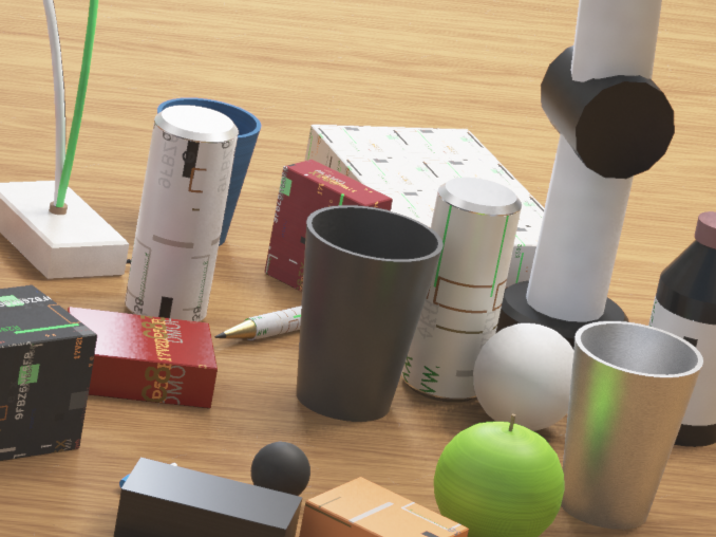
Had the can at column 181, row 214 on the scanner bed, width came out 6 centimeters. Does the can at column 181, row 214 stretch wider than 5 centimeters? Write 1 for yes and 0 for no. 1
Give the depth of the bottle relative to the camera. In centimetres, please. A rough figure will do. 279
